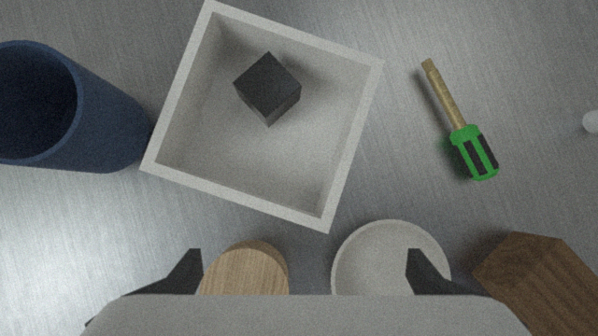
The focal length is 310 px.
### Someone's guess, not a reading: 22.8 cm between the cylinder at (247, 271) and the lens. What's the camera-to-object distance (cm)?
Maybe 20.4 cm.

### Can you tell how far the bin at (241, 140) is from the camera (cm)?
Somewhere near 24.6 cm.

